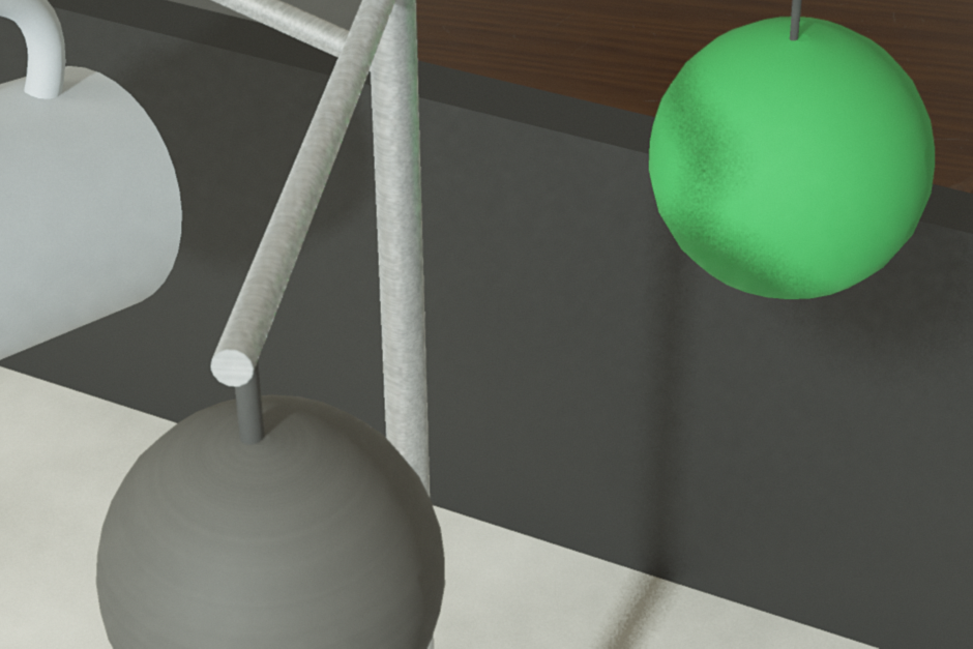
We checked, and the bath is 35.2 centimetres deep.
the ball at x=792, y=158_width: 6.5 centimetres
